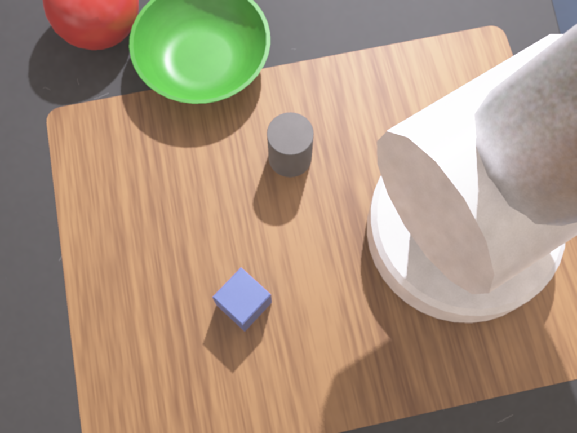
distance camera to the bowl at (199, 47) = 565 millimetres.
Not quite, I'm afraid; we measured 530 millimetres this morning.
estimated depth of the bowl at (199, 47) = 530 millimetres.
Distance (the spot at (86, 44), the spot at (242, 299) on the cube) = 221 millimetres.
